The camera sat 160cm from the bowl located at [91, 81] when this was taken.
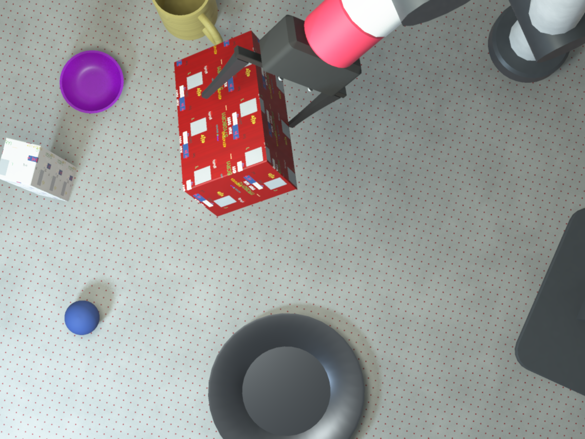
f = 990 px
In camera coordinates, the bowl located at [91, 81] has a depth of 160cm.
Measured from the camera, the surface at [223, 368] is 155.2cm away.
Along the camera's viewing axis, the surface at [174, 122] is 160cm out.
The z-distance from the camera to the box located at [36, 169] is 137.1cm.
